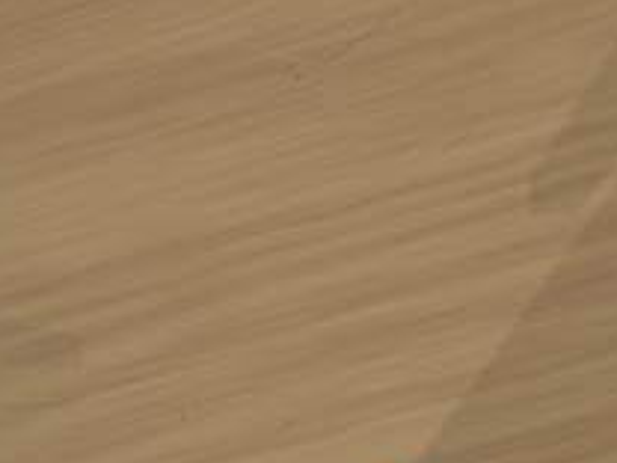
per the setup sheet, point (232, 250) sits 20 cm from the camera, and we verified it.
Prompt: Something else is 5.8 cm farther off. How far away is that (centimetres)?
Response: 25.8 cm.

